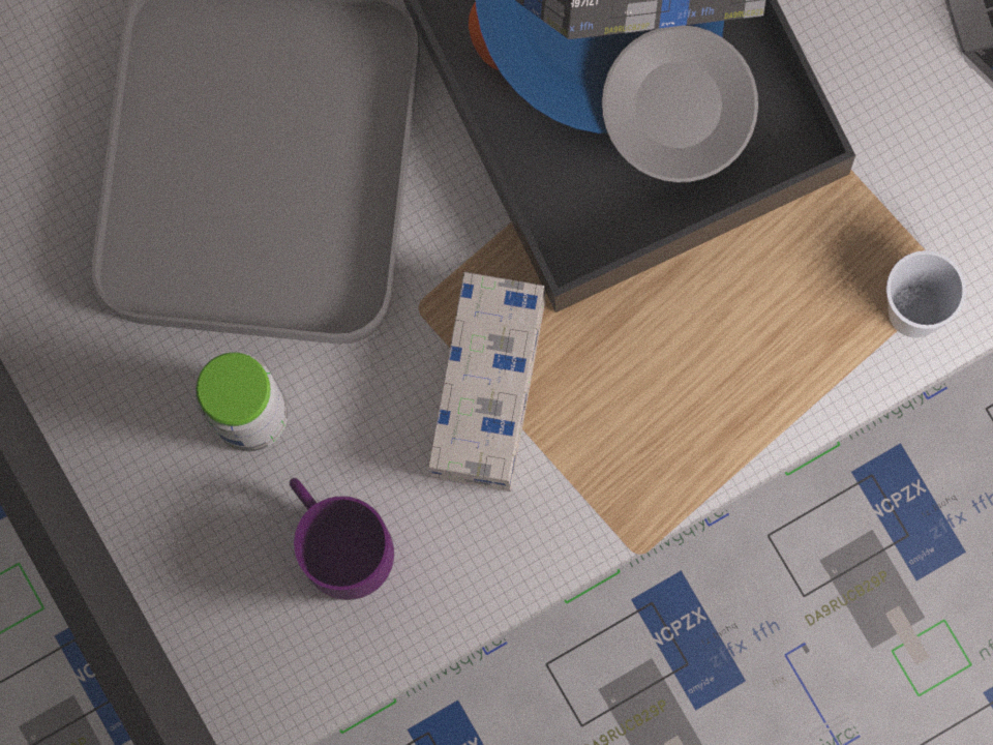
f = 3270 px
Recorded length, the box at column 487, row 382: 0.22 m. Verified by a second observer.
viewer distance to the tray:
3.57 m
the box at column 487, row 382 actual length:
0.22 m
